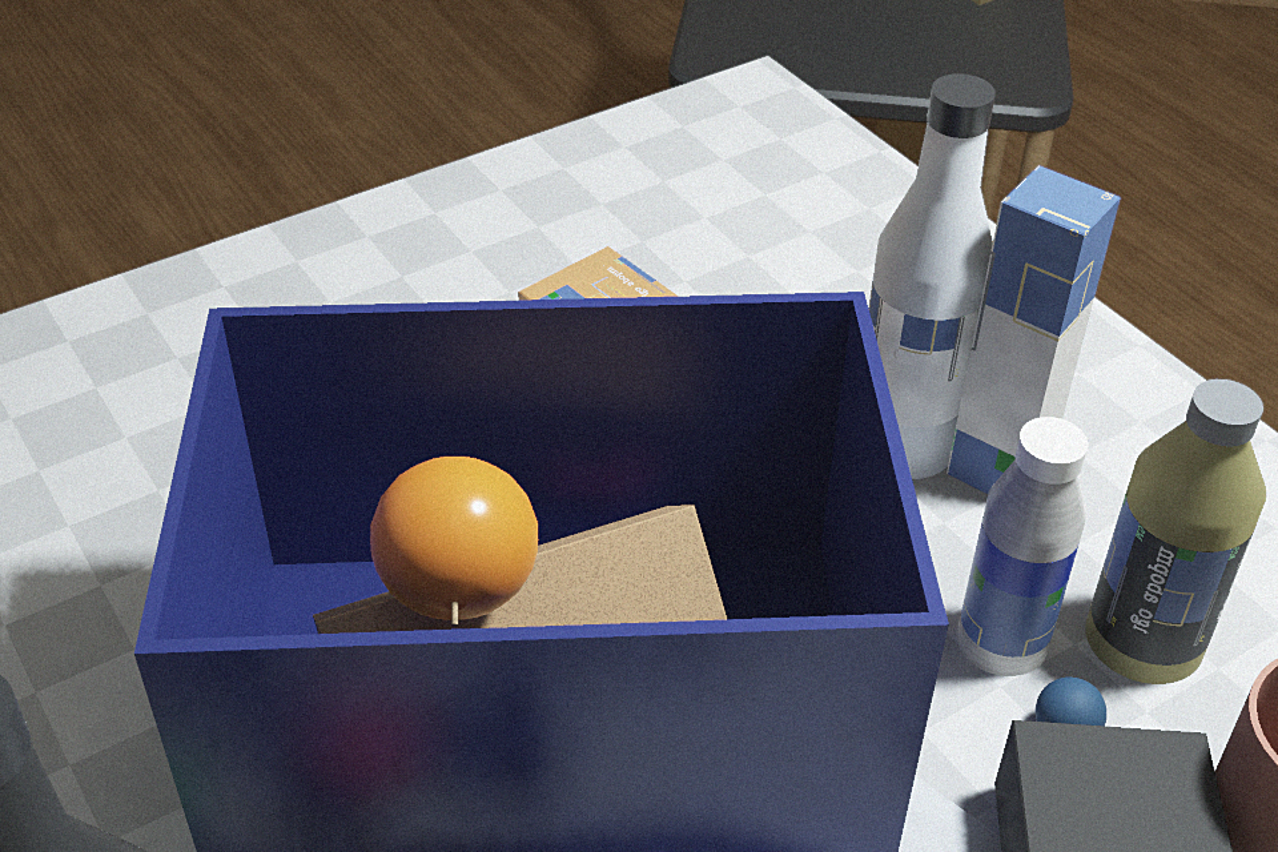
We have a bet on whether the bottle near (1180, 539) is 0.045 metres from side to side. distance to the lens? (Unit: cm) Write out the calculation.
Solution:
Real span ~ 5.8 cm
Edges: (1121, 507), (1244, 553)
Apparent span = sqrt((1244 - 1121)**2 + (553 - 507)**2) = 131 px
Focal length ~ 1620 px
Depth = focal length * real span / apparent span = 1620 * 5.8 / 131 = 71.7 cm
